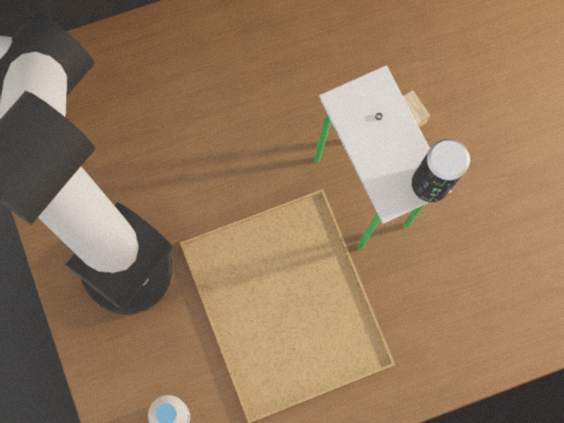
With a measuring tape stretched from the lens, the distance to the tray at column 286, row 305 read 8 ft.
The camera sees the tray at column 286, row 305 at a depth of 8 ft.
